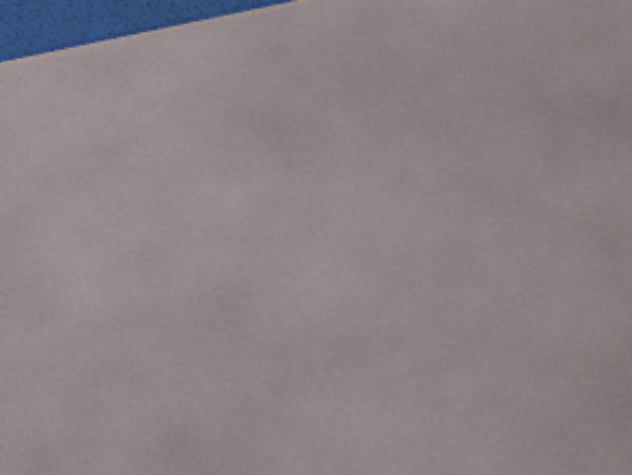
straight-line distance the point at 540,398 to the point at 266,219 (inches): 2.7
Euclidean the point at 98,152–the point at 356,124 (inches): 2.3
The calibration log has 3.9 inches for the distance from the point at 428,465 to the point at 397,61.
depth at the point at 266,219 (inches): 10.4
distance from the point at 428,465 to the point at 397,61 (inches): 3.9
